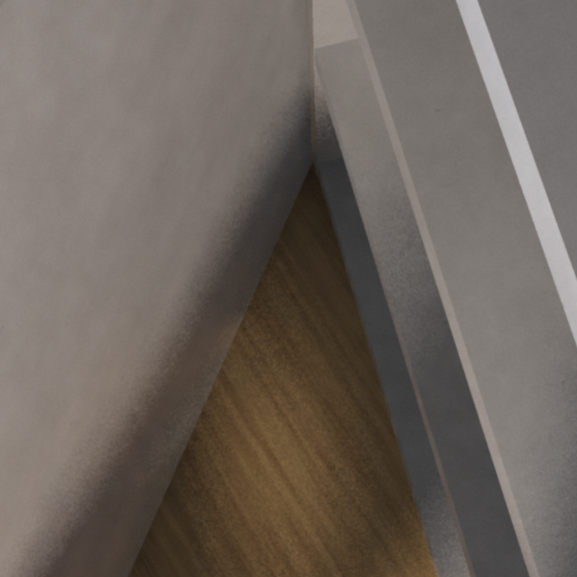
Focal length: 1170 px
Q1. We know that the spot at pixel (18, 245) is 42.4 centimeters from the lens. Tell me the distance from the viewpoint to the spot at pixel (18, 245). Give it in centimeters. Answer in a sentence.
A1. The answer is 42.4 centimeters.

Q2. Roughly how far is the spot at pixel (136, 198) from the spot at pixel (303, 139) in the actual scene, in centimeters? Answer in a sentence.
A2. I get 36 centimeters.

